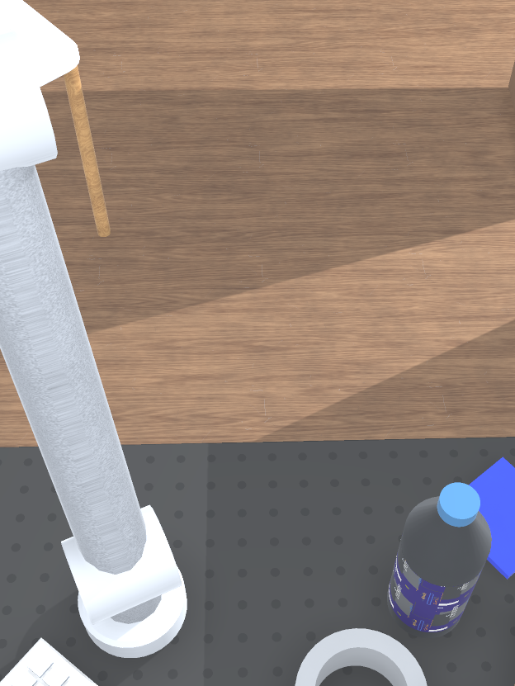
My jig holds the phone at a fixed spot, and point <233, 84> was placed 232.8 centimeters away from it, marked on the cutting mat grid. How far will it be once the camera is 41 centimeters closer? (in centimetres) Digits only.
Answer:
191.8
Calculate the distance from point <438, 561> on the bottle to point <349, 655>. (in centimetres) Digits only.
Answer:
13.8
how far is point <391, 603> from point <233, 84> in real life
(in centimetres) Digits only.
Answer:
172.5
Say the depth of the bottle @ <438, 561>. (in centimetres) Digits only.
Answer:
72.6
